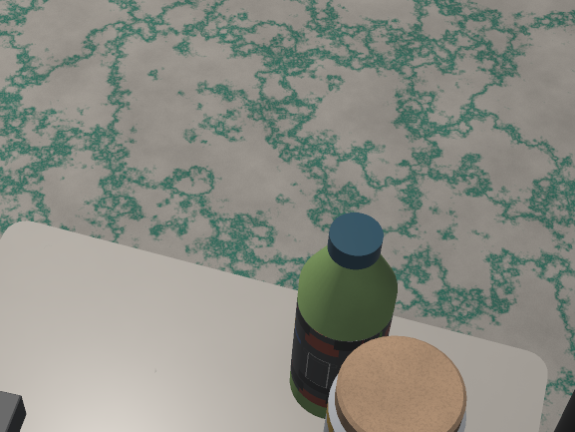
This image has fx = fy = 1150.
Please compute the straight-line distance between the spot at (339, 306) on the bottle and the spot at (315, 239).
188 mm.
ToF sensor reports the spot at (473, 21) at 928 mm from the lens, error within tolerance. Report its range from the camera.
928 mm.
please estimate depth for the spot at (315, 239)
786 mm.
